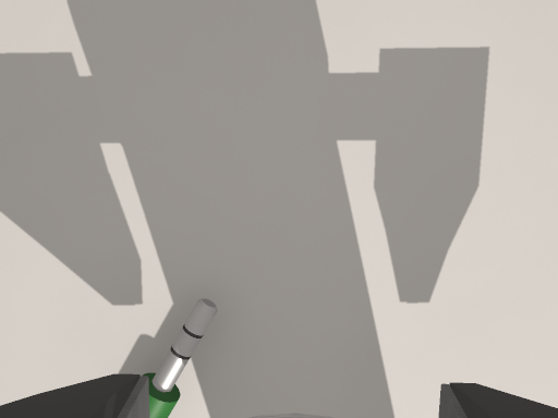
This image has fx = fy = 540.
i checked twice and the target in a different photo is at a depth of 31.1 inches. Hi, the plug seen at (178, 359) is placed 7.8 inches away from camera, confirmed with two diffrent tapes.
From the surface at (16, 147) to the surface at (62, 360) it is 3.3 inches.
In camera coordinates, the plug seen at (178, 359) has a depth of 7.8 inches.
